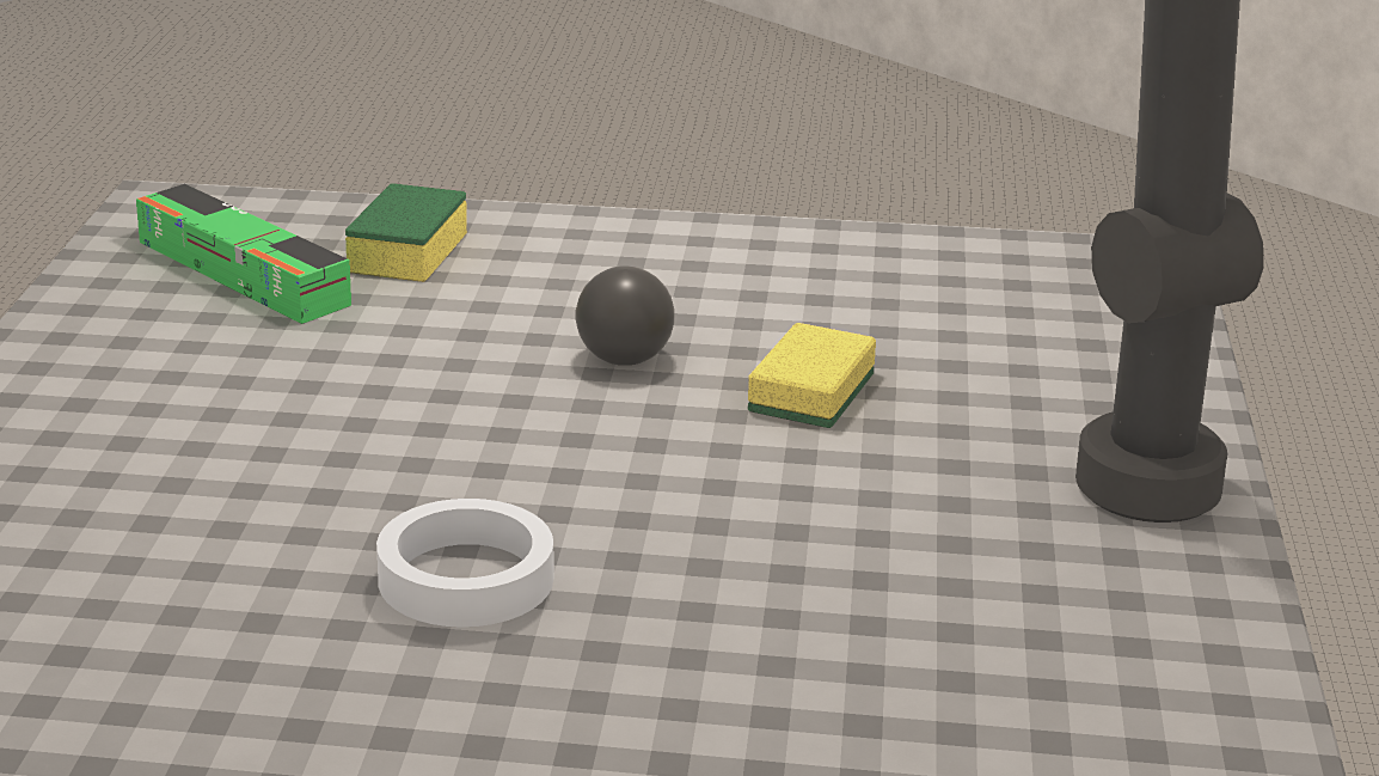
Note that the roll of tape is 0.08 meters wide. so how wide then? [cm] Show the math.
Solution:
Physical span = 8.0 cm (your figure)
No estimate is needed, so the answer is 8.0 cm.
